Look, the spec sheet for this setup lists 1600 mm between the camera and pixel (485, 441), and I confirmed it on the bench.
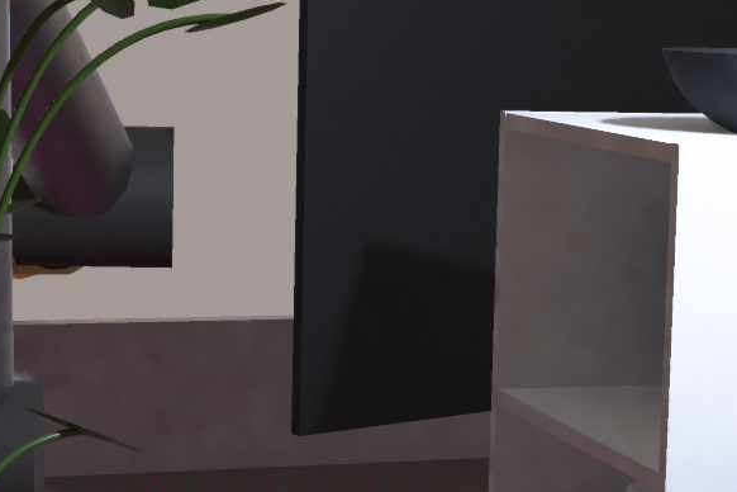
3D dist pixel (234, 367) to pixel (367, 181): 364 mm.
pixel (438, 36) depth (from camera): 1226 mm.
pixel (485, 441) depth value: 1600 mm.
